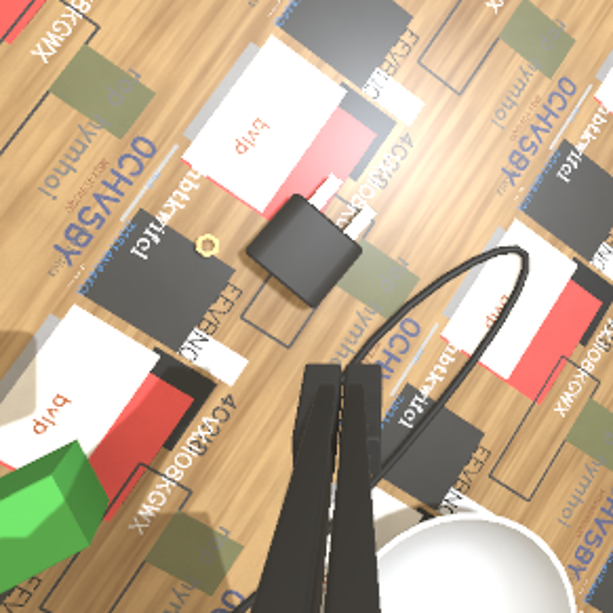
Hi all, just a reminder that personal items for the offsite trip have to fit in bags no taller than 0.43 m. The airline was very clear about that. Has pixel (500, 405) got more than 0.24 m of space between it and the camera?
Yes
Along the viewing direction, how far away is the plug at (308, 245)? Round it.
About 0.3 m
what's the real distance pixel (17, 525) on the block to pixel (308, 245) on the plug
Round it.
About 0.16 m
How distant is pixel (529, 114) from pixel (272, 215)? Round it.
About 0.14 m
